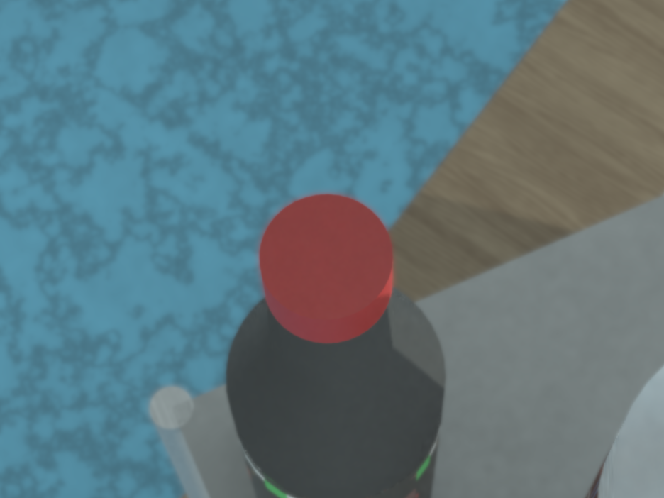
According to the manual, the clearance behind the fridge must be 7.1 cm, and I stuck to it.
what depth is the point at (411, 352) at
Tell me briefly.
Roughly 45.2 cm.
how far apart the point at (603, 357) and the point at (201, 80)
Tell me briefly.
Looks like 176.5 cm.
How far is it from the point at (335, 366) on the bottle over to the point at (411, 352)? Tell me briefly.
It's about 3.8 cm.
